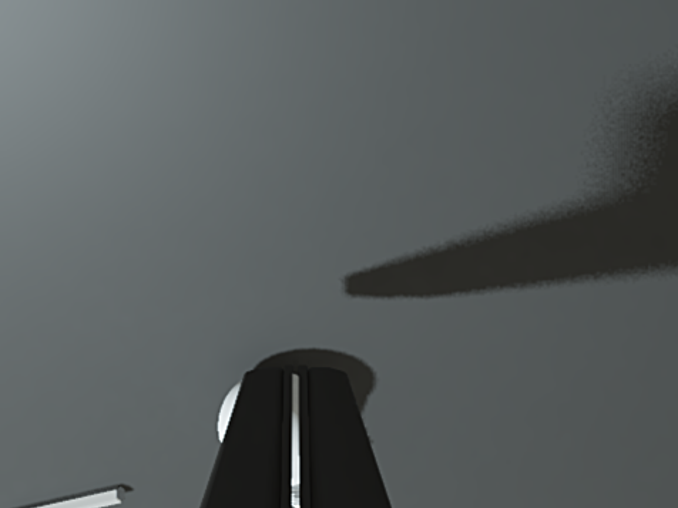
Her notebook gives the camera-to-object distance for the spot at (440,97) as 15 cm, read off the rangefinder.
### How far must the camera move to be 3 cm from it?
12 cm

